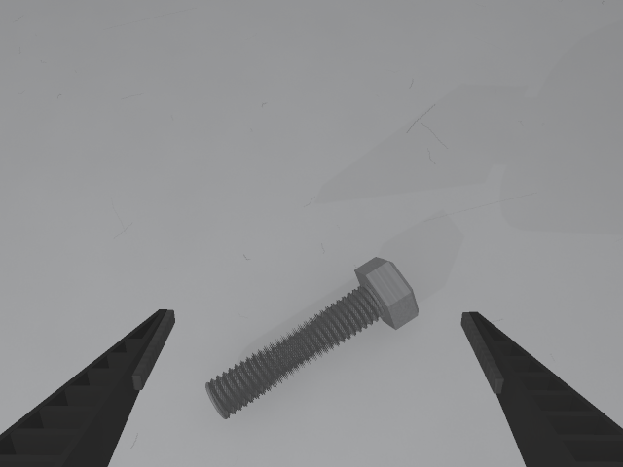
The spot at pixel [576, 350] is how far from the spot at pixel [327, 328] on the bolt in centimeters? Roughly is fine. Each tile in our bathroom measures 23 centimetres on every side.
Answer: ~10 centimetres
